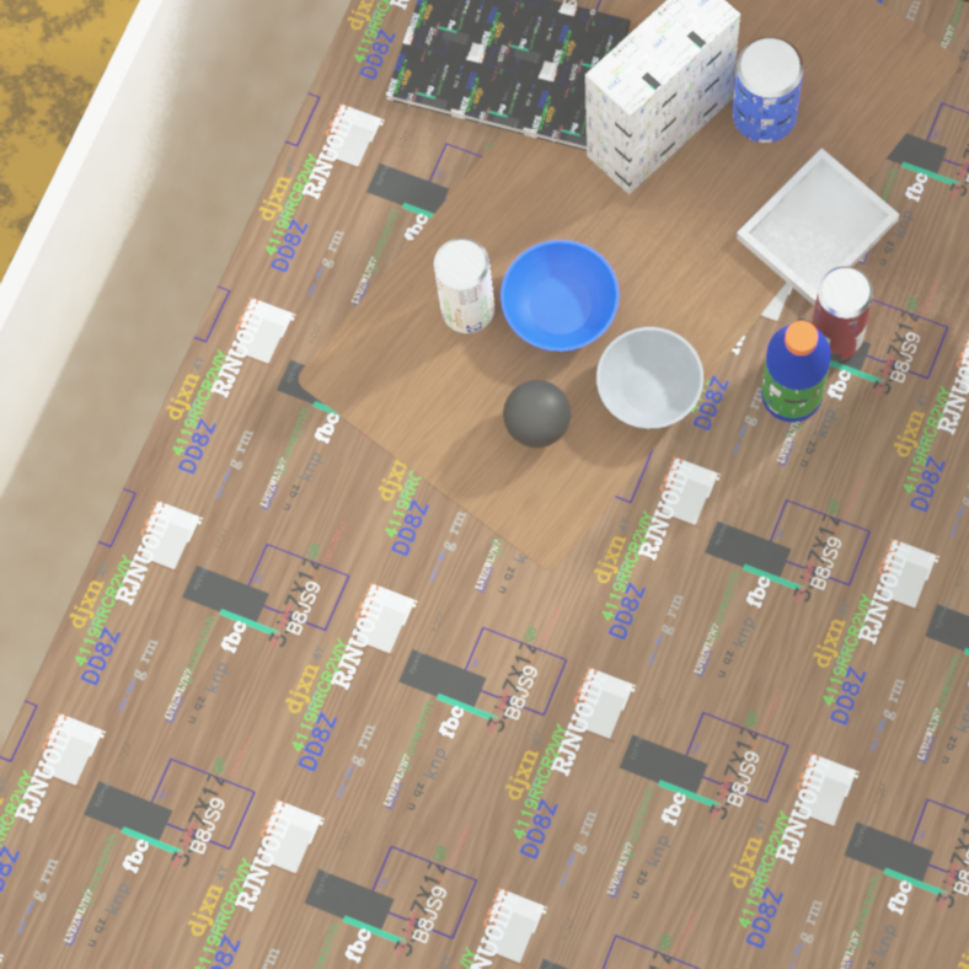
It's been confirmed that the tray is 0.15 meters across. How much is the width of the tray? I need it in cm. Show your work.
Physical size = 15.0 cm, as given
Answer: 15.0 cm
